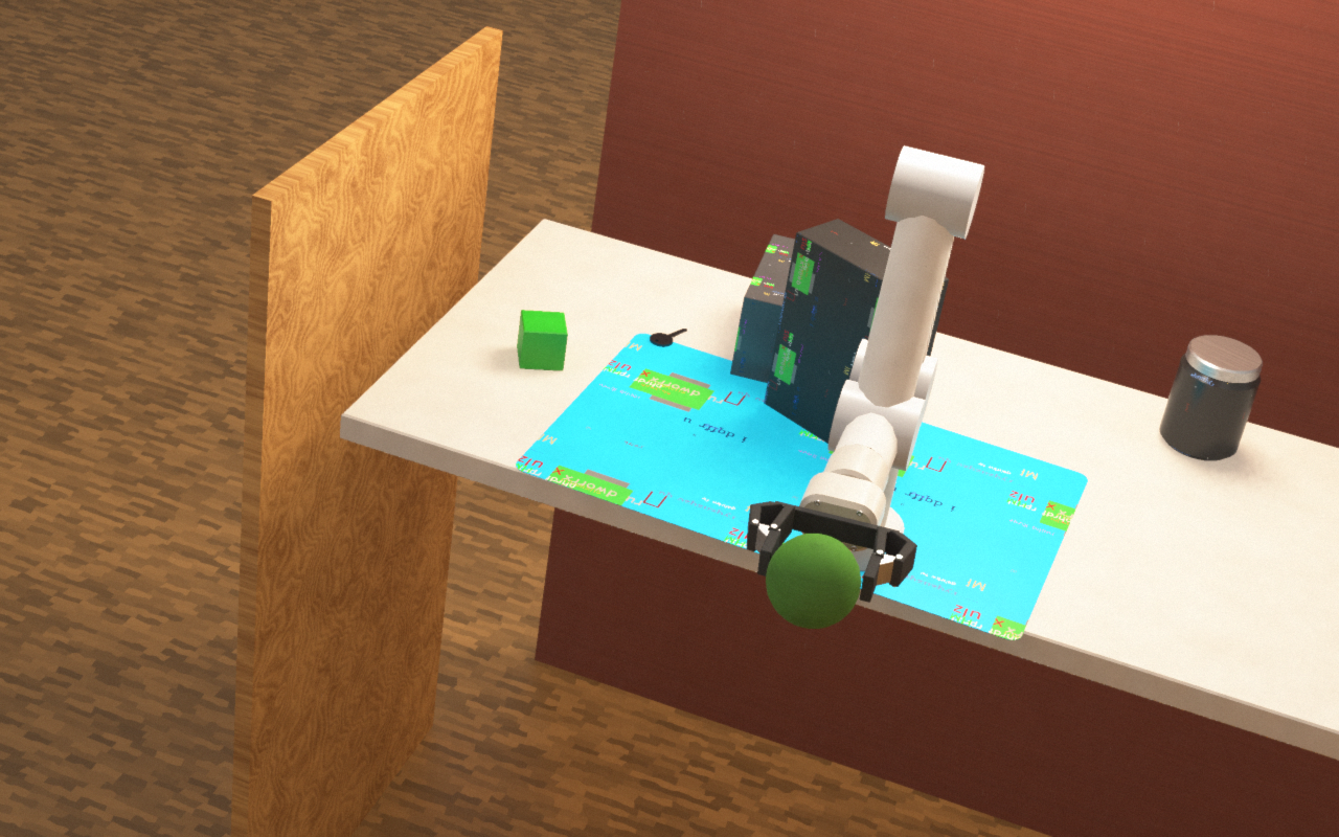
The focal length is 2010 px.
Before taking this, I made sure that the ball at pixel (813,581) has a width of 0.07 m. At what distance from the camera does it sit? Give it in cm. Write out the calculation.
Physical size = 7.0 cm (your figure)
Edges: (766, 581), (860, 581)
Size in pixels = 860 - 766 = 94 px
Distance from the camera = focal length * physical size / size in pixels = 2010 * 7.0 / 94 = 149.7 cm
